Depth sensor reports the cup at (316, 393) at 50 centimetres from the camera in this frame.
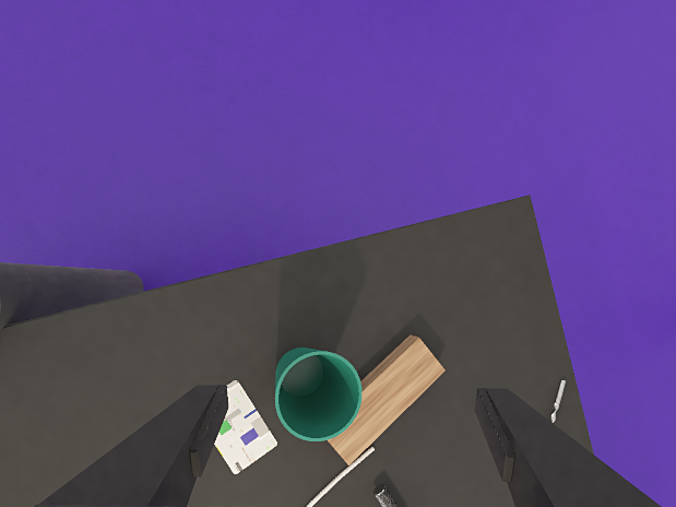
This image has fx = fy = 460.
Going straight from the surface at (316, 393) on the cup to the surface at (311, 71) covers 106.9 centimetres.
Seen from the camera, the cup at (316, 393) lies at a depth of 50 centimetres.
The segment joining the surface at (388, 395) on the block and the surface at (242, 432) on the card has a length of 16.3 centimetres.
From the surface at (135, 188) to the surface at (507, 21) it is 126.9 centimetres.
